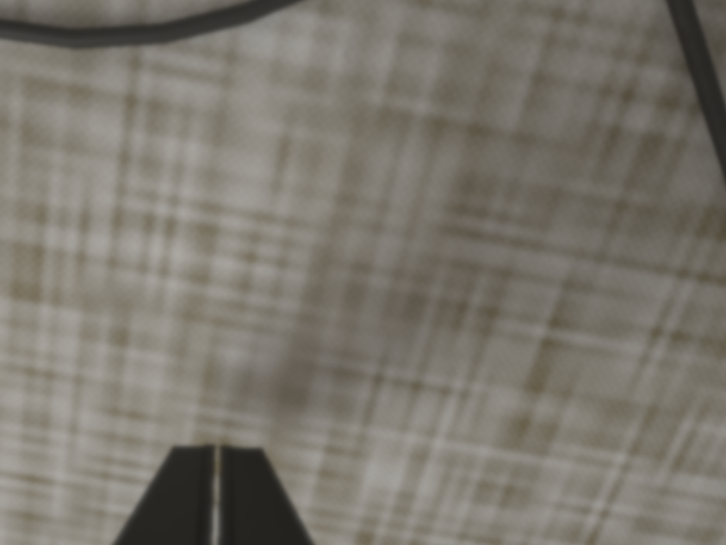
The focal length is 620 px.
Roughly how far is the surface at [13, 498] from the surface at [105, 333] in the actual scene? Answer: 47 mm
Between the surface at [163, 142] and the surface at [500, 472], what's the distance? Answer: 98 mm
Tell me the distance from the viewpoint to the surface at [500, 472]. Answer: 140 mm
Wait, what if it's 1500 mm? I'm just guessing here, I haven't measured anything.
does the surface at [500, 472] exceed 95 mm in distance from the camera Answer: Yes
